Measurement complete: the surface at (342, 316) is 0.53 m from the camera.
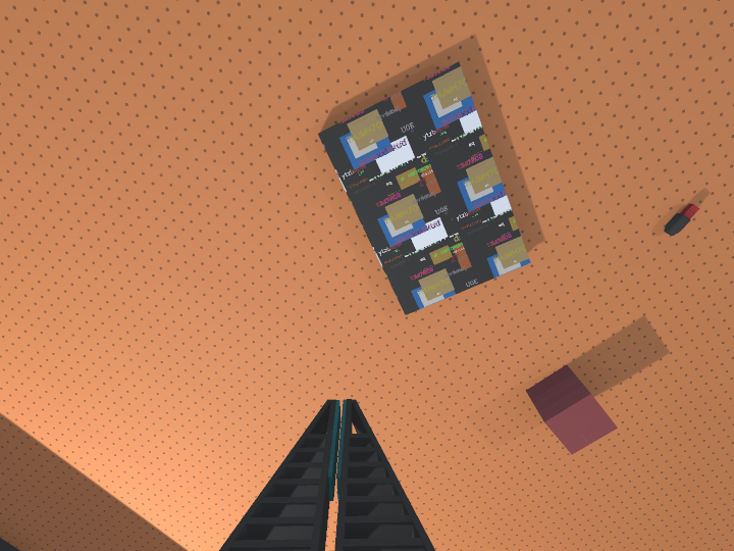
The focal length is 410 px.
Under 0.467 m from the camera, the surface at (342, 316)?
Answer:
no
